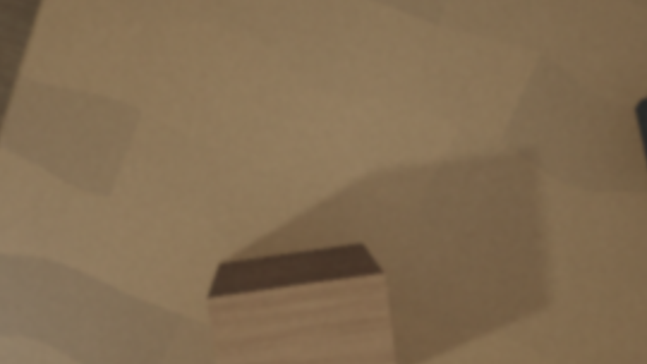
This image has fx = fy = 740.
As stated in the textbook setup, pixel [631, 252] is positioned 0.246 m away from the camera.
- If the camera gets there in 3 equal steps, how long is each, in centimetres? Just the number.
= 8.2
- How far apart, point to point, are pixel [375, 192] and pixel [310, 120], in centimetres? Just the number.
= 3.1
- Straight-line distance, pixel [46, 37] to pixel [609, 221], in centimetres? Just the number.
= 18.9
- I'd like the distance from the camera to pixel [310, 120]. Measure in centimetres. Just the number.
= 23.5
